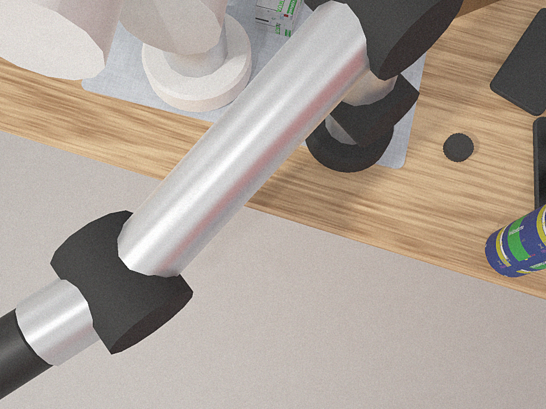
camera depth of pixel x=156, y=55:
552 mm
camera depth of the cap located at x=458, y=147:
555 mm
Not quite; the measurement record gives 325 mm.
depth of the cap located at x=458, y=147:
325 mm
